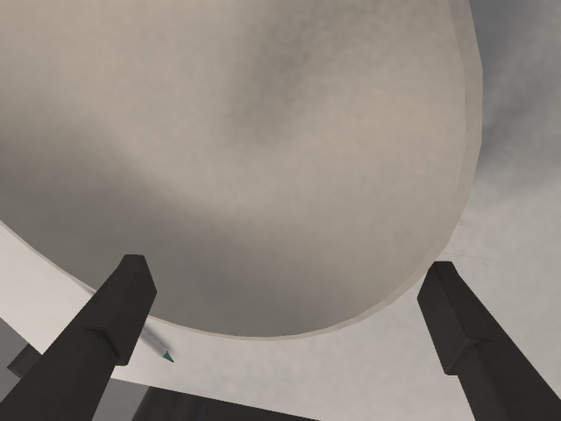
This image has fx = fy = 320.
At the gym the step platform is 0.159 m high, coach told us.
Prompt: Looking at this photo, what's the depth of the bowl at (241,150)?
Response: 0.127 m

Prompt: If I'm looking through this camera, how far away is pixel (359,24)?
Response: 0.08 m

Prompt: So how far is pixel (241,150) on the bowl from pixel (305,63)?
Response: 0.041 m

